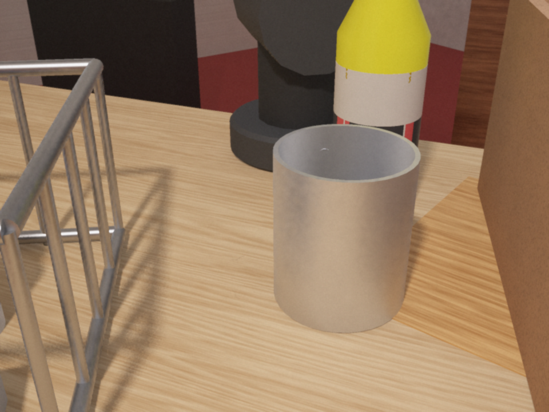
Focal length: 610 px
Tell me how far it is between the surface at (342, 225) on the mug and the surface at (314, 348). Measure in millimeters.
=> around 79 mm
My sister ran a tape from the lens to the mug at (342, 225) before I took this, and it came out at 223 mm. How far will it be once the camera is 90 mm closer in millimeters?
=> 133 mm
